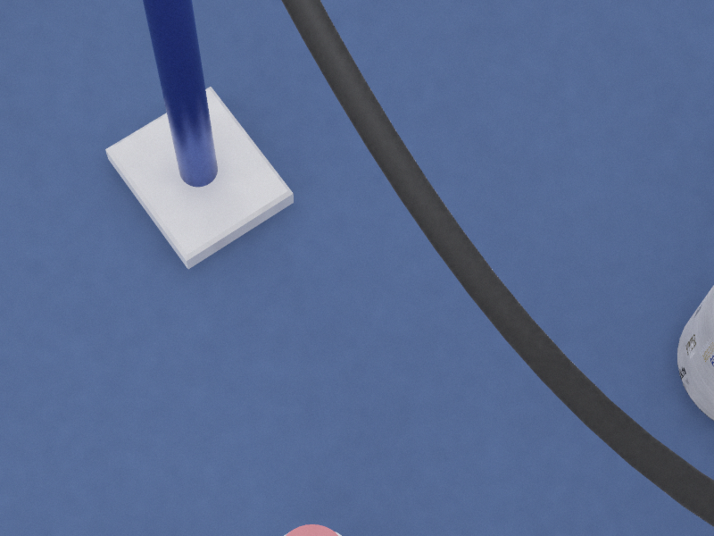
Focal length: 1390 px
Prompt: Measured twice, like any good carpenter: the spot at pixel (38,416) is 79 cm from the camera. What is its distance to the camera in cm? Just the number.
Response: 79

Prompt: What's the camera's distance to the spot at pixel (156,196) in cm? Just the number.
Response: 82.5

